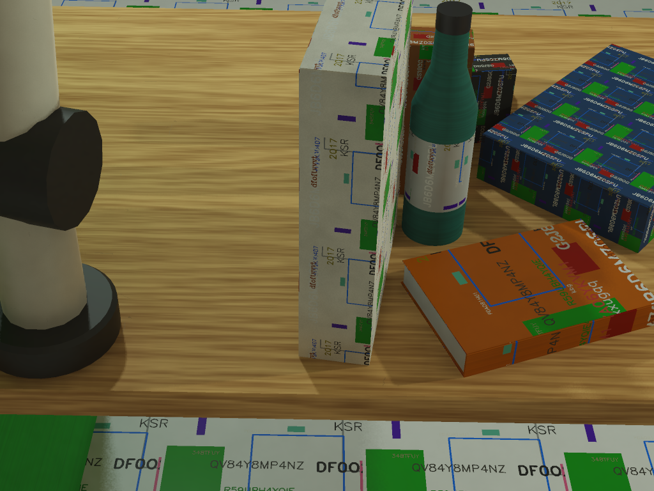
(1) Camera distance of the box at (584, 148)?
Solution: ~1.018 metres
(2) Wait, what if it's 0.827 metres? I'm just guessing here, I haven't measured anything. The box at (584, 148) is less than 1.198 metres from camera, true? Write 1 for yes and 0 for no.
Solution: 1
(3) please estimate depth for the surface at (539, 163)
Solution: ~1.004 metres
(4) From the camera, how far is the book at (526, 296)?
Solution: ~0.885 metres
